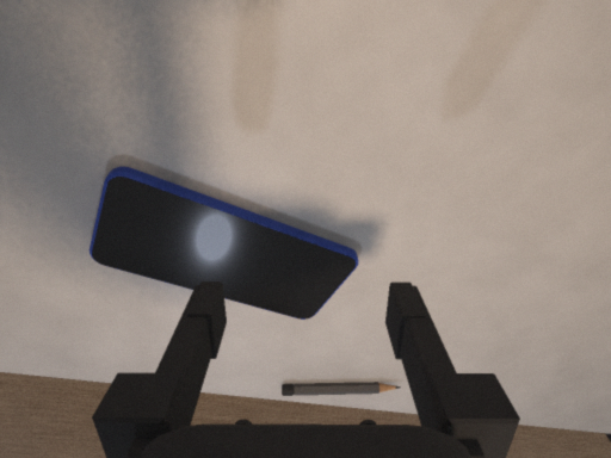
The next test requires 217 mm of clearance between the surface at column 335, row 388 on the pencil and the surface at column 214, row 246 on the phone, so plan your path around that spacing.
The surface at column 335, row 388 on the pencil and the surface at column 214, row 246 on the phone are 213 mm apart.
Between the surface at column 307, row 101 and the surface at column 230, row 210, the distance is 75 mm.
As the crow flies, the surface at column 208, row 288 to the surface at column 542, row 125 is 190 mm.
